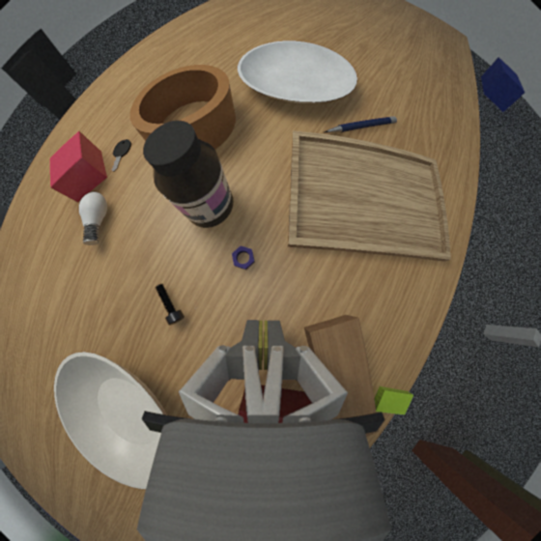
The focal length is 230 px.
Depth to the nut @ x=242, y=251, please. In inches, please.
about 7.1 inches
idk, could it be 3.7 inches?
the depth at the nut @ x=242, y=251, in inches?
about 7.1 inches
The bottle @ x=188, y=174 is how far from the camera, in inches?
about 4.5 inches
